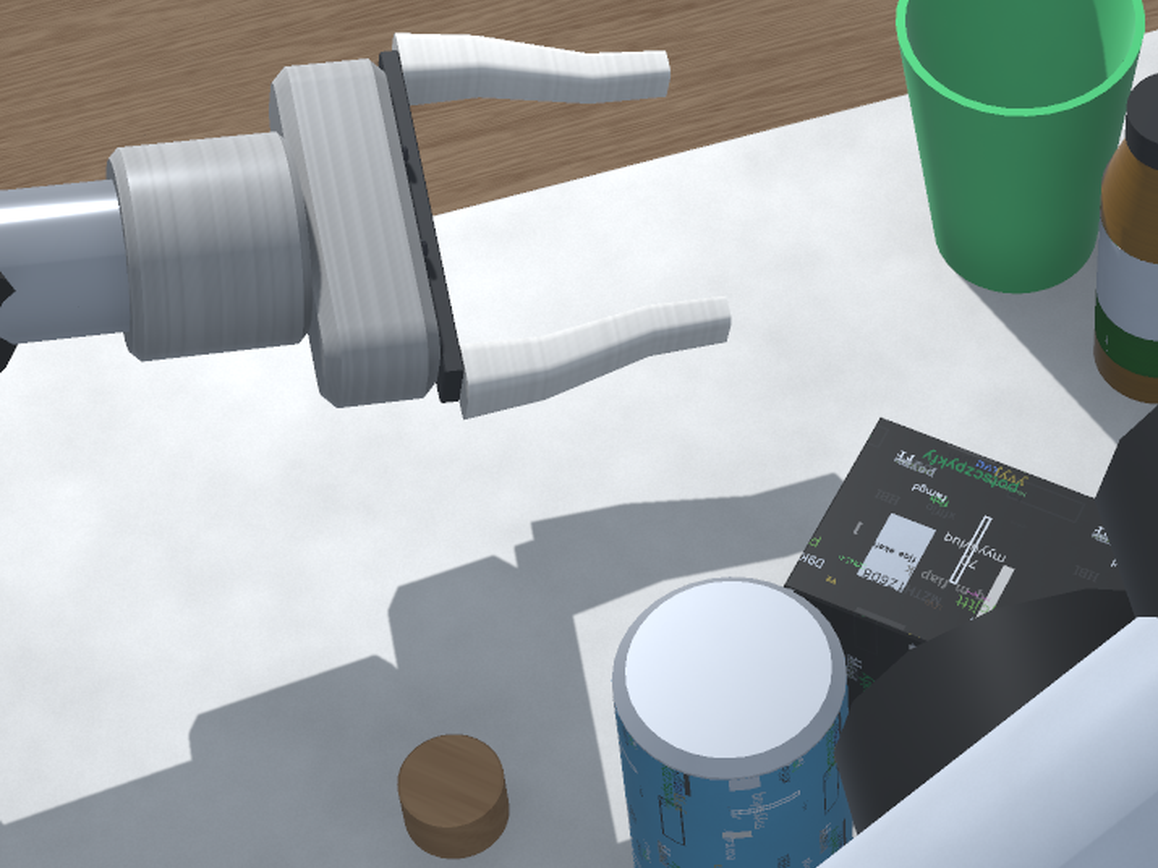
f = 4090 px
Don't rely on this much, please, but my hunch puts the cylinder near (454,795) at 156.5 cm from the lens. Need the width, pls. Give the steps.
Depth ≈ 123.8 cm
Edges: (402, 806), (505, 787)
Apparent size = √((505 − 402)² + (806 − 787)²) = 105 px
Physical size = depth × apparent size ÷ focal length = 123.8 × 105 ÷ 4090 = 3.2 cm
